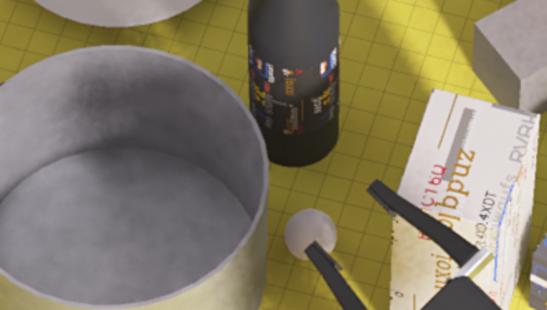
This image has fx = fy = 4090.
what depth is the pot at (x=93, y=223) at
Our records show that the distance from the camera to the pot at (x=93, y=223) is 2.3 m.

2.3 m

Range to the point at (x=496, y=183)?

2.2 m

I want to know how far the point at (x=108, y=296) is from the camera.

2.3 m

